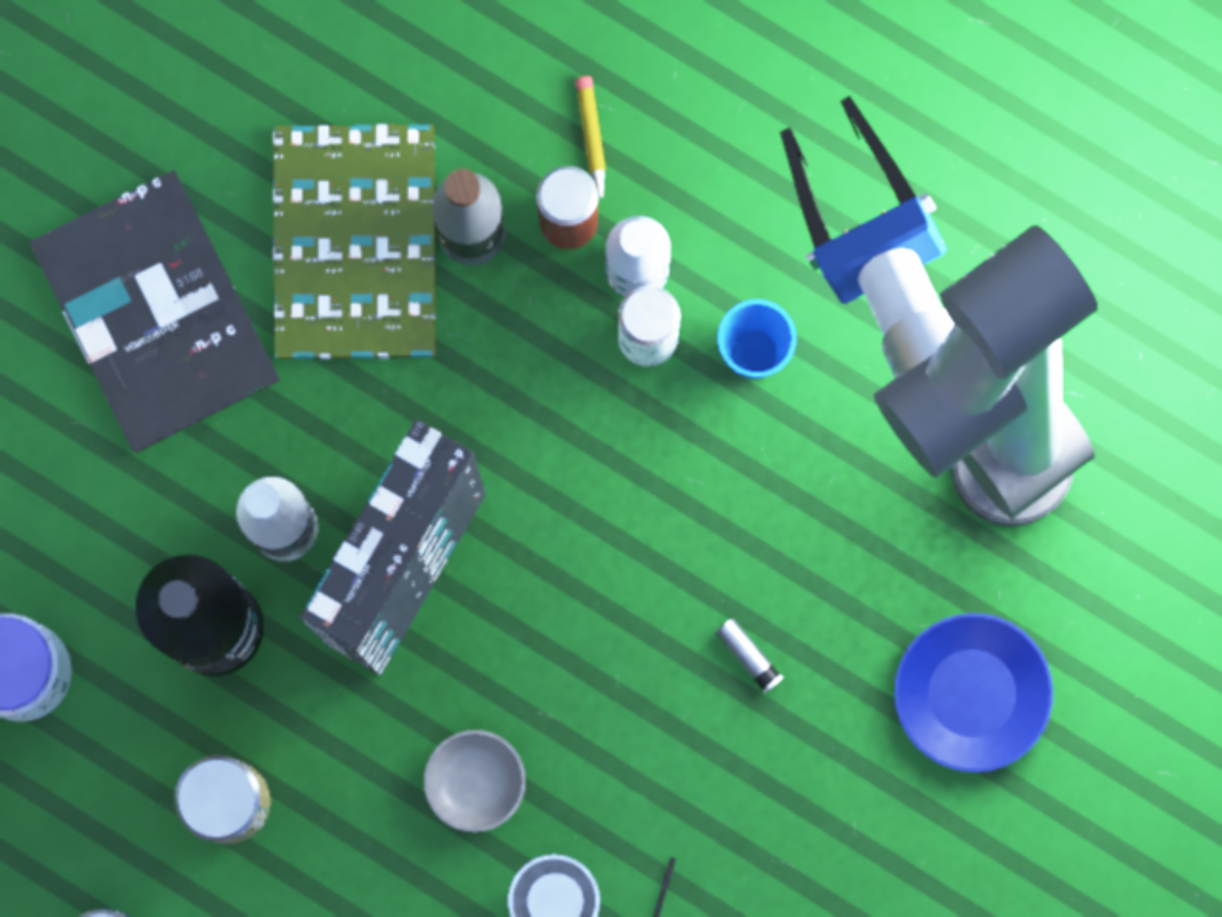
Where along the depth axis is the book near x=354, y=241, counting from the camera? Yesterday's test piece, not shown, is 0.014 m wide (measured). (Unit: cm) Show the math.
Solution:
Physical span ≈ 14.3 cm
Edge pixels: (275, 241), (434, 241)
Span in the image = 434 - 275 = 159 px
Focal length ≈ 3990 px
Depth = focal length · physical span / span in the image = 3990 · 14.3 / 159 = 358.8 cm
